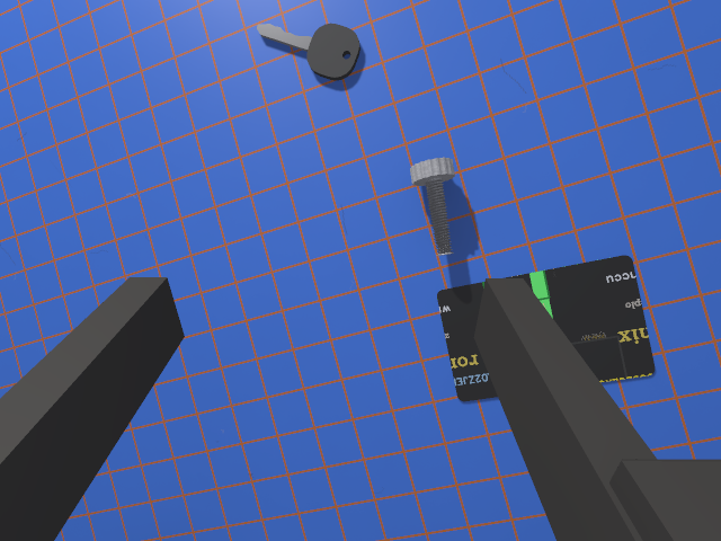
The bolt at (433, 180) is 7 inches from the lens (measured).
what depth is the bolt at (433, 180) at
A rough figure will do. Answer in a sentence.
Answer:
The bolt at (433, 180) has a depth from the camera of 7 inches.
